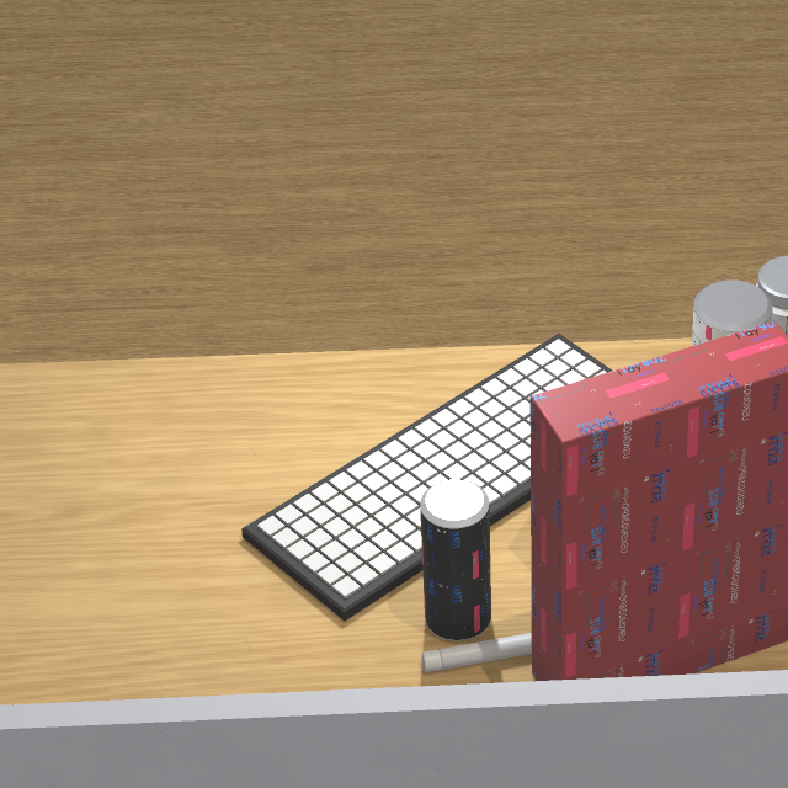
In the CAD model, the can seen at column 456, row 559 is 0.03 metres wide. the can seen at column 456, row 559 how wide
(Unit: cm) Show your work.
Physical size ~ 3.0 cm (your figure)
No estimate is needed, so the answer is 3.0 cm.
